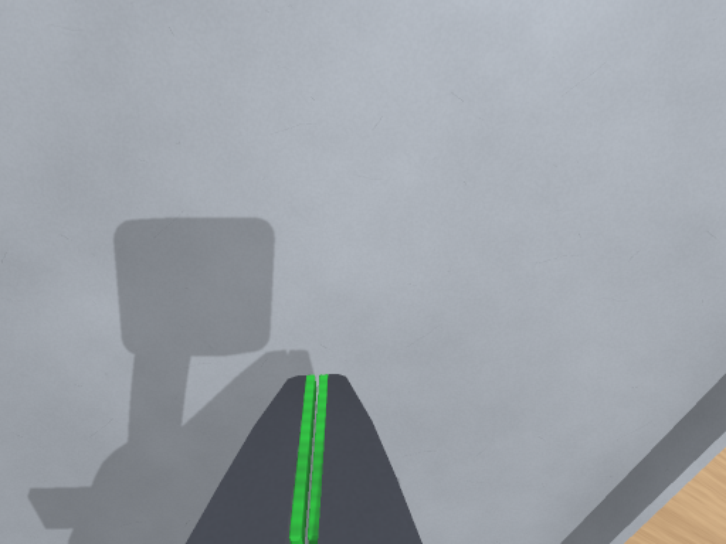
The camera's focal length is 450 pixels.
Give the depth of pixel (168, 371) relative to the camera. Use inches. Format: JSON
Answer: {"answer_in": 5.4}
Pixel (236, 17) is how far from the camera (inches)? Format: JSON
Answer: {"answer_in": 4}
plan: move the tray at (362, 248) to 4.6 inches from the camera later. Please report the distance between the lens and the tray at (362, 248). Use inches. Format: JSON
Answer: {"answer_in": 4.8}
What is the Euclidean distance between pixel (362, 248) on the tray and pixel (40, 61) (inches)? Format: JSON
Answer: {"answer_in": 3.5}
